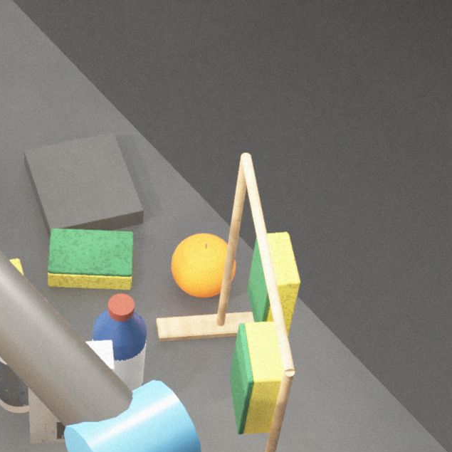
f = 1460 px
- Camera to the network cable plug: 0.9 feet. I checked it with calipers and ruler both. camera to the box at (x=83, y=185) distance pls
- 6.4 feet
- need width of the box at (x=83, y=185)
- 0.4 feet
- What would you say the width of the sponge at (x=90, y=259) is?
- 0.3 feet
